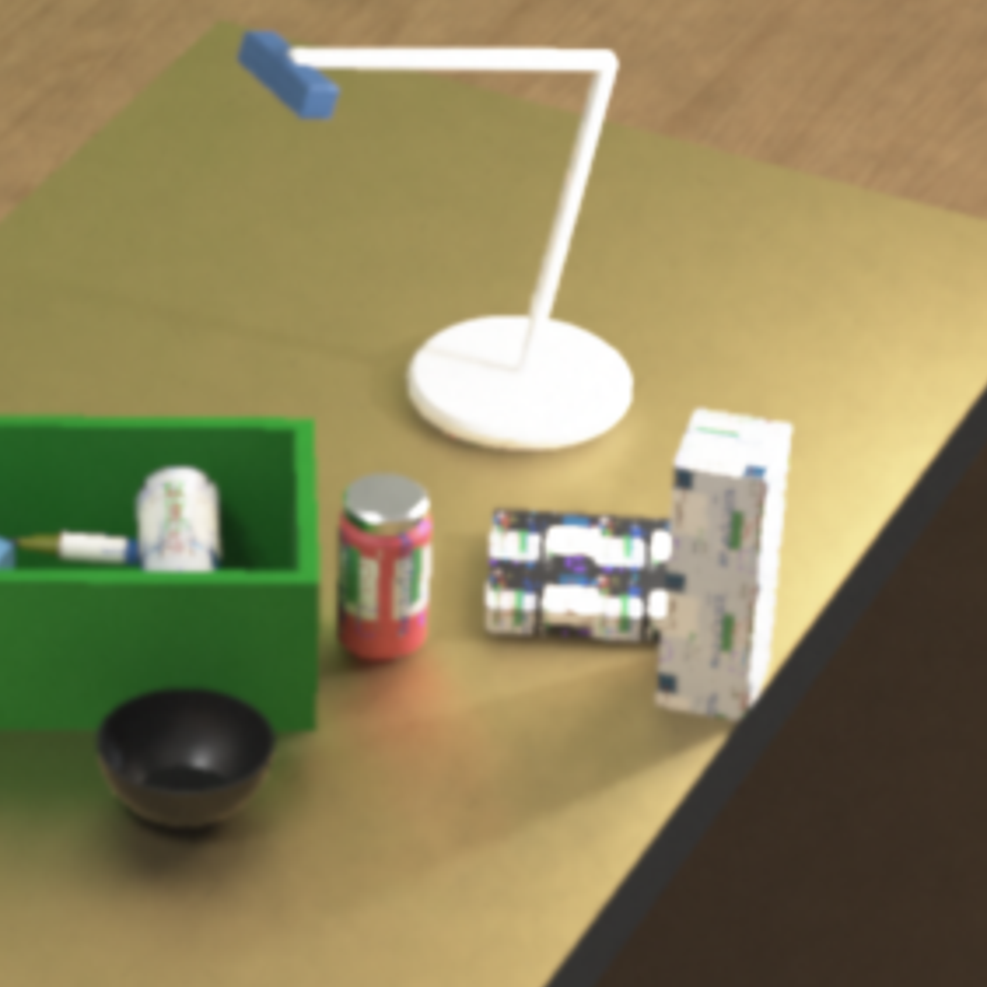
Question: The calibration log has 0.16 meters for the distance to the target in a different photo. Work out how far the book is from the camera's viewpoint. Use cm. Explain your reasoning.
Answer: Physical size ≈ 11.9 cm
Endpoints: (493, 569), (664, 580)
Size in pixels = √((664 - 493)² + (580 - 569)²) = 171 px
Focal length ≈ 5140 px
Distance = focal length · physical size / size in pixels = 5140 · 11.9 / 171 = 357.7 cm
